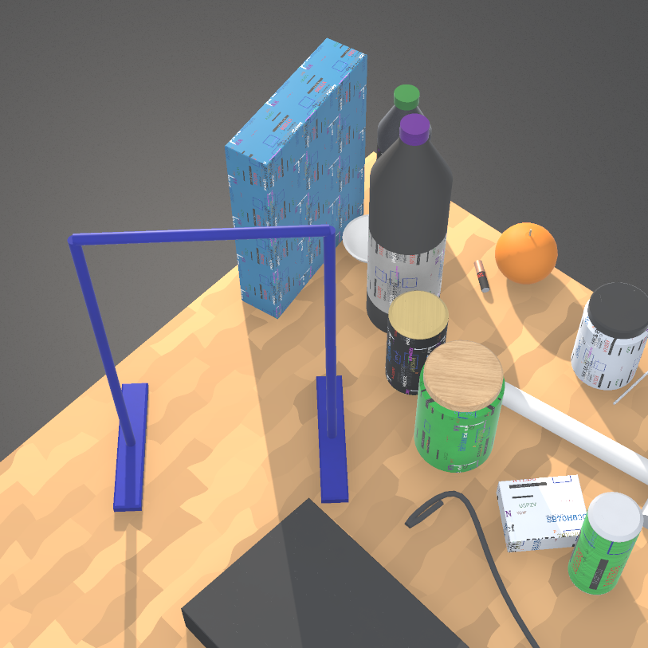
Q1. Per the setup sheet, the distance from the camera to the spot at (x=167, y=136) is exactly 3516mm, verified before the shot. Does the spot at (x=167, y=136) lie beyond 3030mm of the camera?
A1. Yes.

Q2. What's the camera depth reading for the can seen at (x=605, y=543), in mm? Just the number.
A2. 1432

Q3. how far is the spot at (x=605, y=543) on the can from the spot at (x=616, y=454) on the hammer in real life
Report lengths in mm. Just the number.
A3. 234

